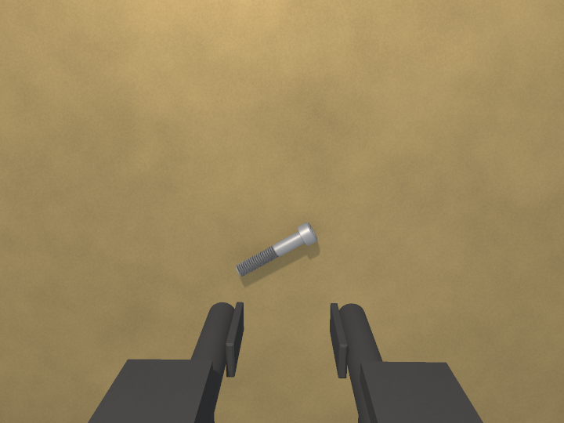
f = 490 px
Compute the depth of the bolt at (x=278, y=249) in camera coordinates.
Approx. 20.8cm.
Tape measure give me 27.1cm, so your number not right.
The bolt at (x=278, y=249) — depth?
27.1cm.
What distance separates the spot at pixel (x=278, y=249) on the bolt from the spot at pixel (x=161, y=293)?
Approx. 7.7cm.
